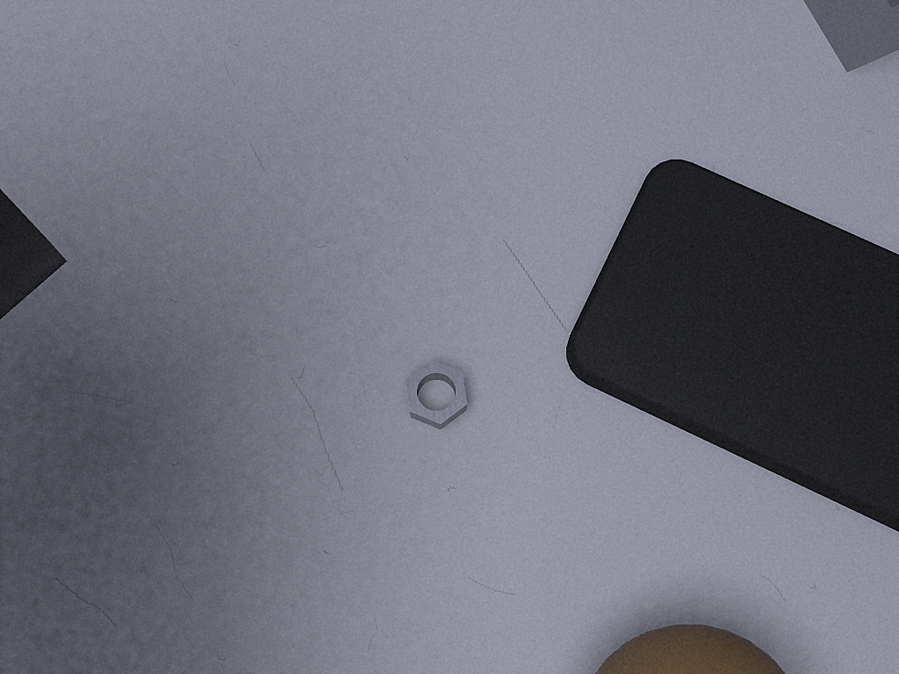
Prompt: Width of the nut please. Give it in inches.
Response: about 0.6 inches

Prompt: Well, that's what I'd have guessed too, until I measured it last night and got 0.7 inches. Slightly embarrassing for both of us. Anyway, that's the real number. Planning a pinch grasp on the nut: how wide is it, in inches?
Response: 0.7 inches

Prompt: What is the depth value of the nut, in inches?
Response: about 15.1 inches

